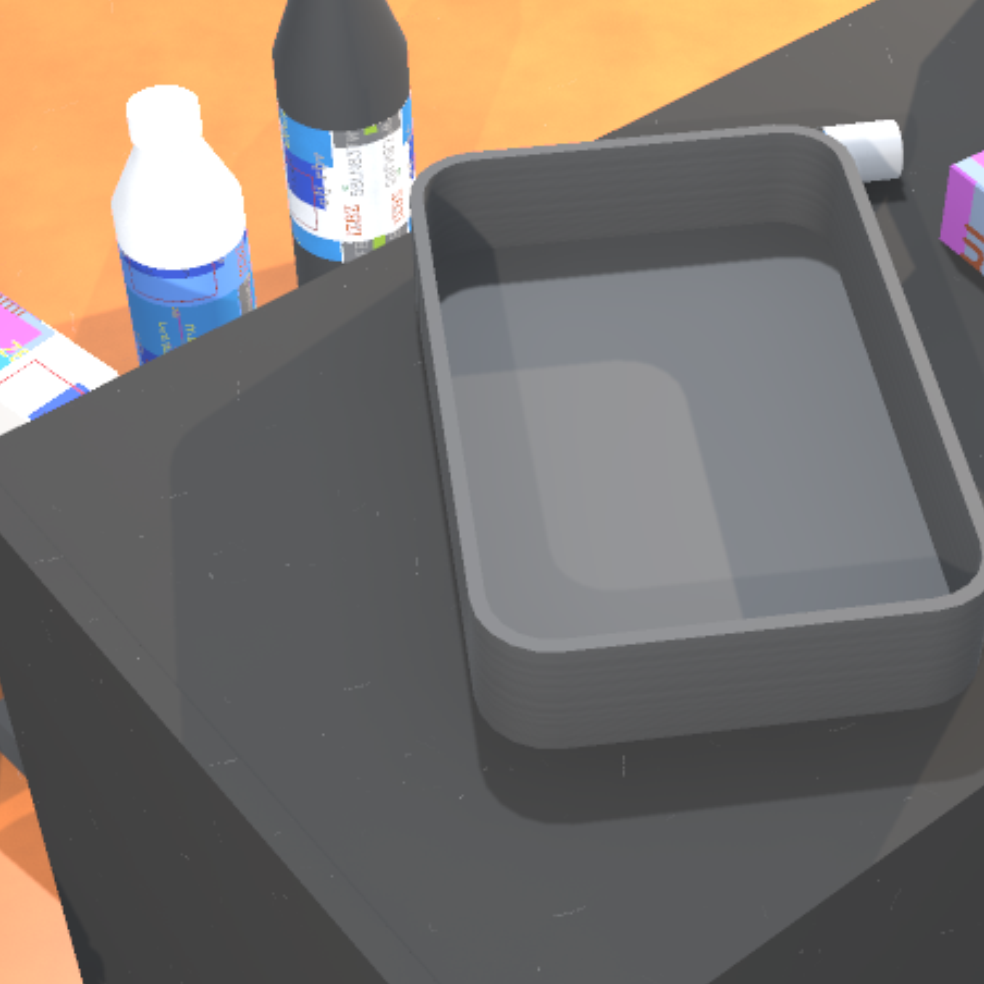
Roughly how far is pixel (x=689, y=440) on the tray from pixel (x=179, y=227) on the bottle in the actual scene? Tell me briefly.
Close to 39.5 centimeters.
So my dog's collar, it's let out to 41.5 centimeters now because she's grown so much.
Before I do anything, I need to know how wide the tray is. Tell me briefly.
13.1 centimeters, roughly.
